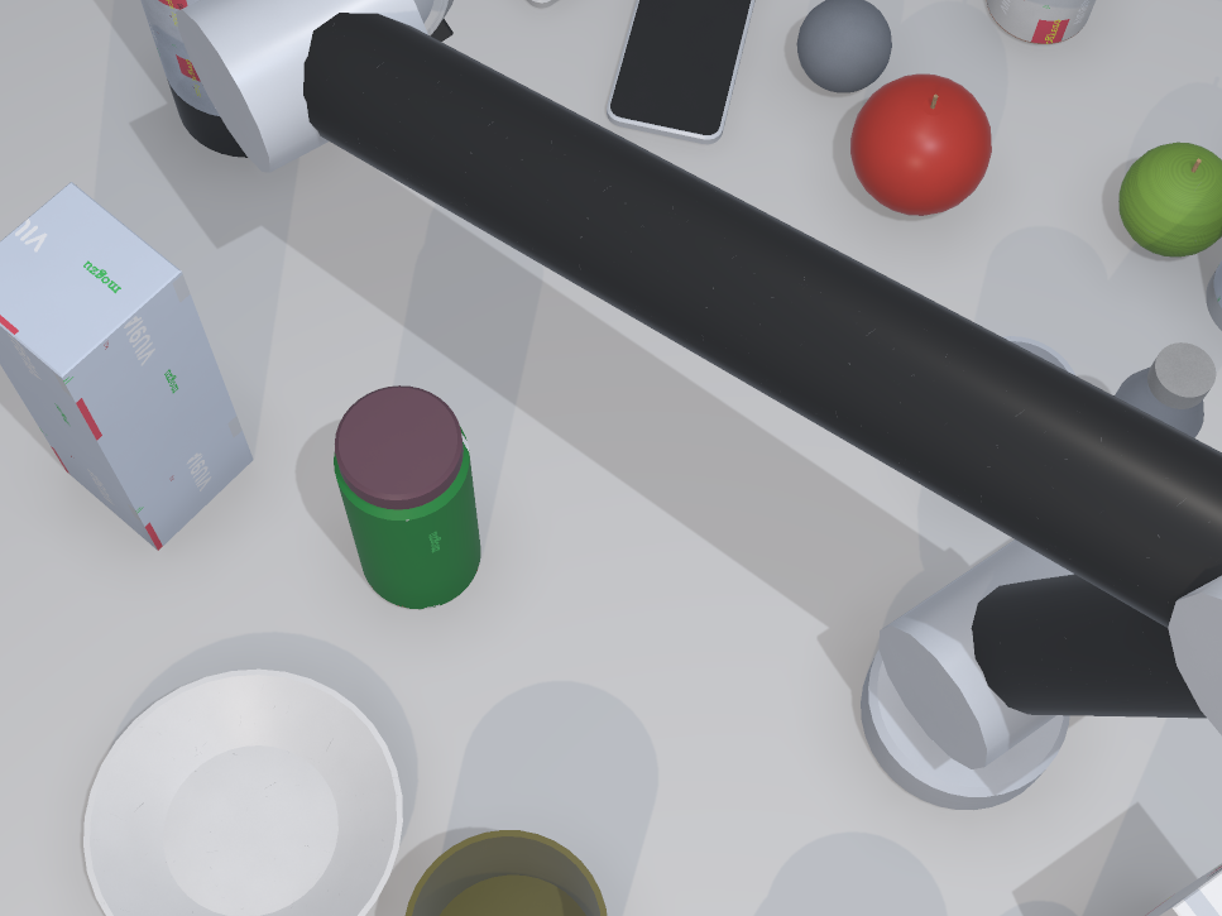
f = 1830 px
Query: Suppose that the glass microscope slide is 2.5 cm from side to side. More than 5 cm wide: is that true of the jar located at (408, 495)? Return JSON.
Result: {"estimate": true}
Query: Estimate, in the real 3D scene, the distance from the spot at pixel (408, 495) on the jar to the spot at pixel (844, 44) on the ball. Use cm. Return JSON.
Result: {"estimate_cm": 41.5}
